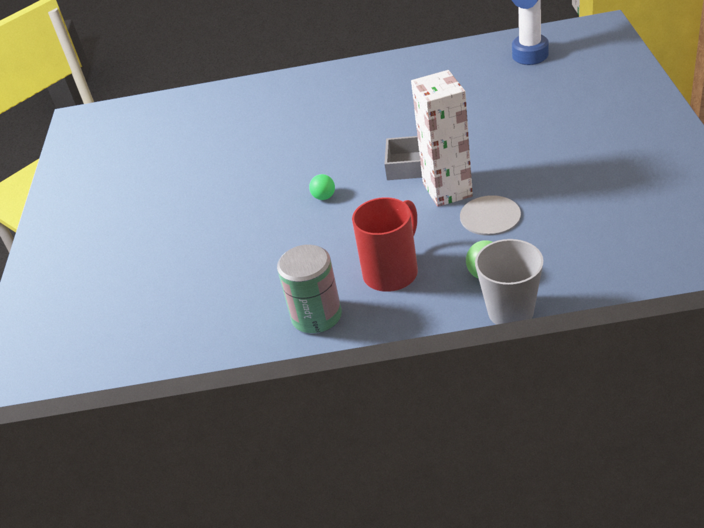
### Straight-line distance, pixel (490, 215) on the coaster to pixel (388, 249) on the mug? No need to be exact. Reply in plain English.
I'd say 22cm.

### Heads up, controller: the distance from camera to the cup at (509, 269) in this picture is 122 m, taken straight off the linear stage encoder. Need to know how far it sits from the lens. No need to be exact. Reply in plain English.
That 122 m doesn't fit this picture. I'd estimate 122cm.

